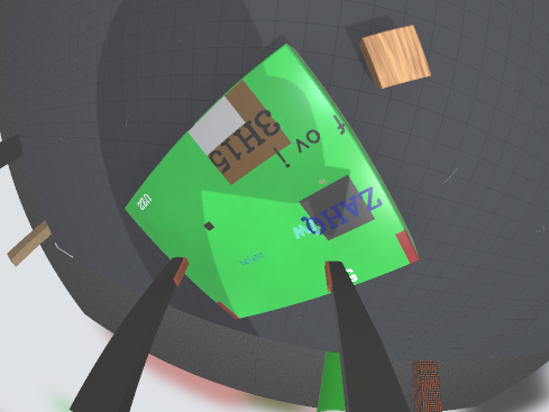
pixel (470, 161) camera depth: 0.104 m
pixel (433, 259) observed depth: 0.142 m
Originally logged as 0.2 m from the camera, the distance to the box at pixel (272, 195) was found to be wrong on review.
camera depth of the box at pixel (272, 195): 0.126 m
